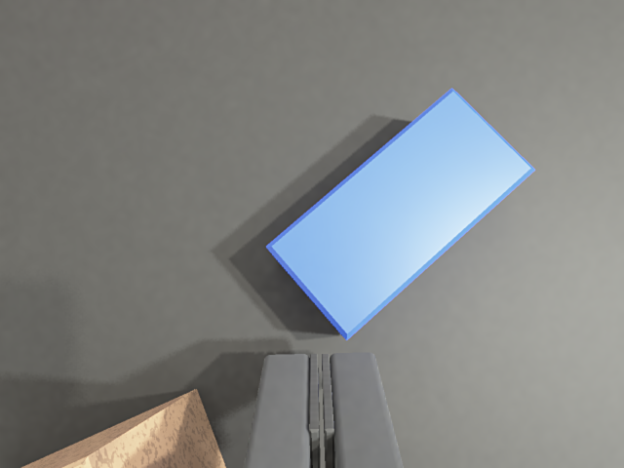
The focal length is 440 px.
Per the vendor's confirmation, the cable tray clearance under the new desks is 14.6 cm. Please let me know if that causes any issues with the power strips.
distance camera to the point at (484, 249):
16.2 cm
